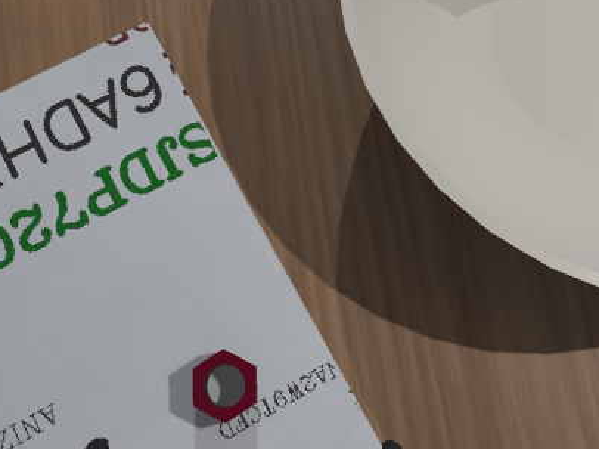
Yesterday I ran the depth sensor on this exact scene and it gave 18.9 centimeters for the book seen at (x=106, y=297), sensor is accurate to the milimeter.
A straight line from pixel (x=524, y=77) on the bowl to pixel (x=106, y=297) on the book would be 13.8 centimeters long.
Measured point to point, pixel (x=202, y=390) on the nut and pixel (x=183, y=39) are 10.9 centimeters apart.
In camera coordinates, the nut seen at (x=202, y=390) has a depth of 17.6 centimeters.
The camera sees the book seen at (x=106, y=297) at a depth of 18.9 centimeters.
